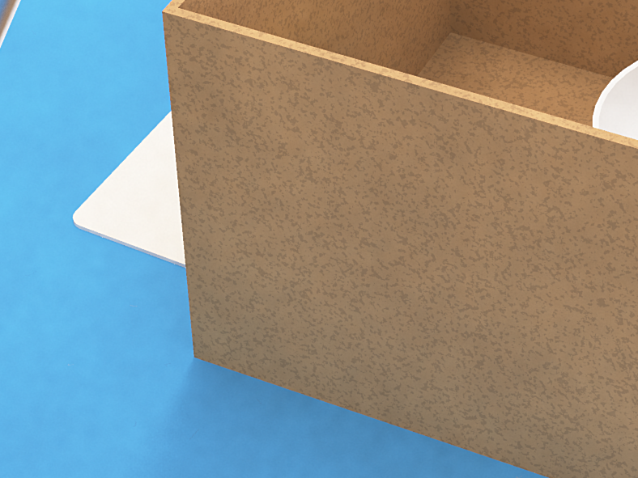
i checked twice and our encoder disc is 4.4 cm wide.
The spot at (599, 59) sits 155.3 cm from the camera.
